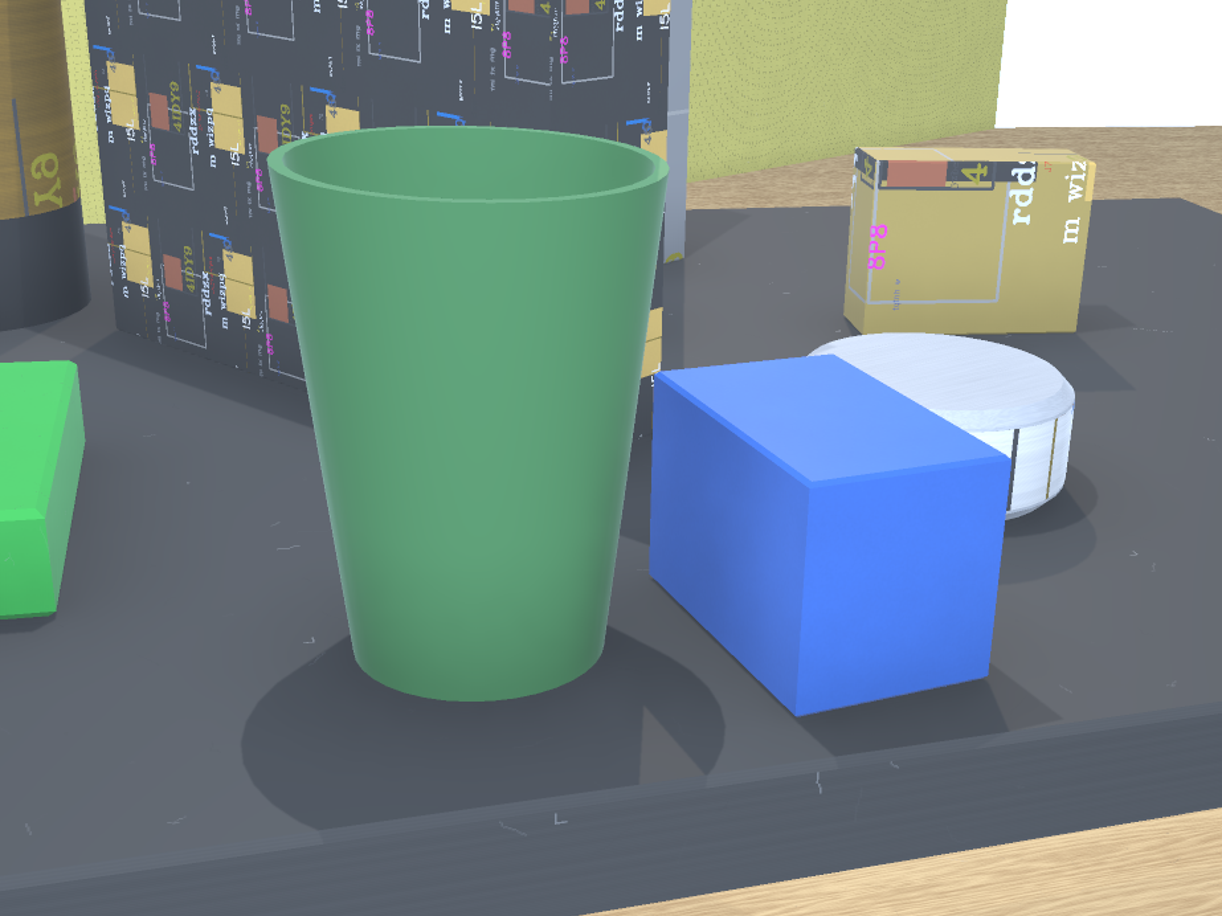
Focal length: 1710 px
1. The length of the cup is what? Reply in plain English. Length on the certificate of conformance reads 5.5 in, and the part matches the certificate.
Using the given value, 5.5 in.
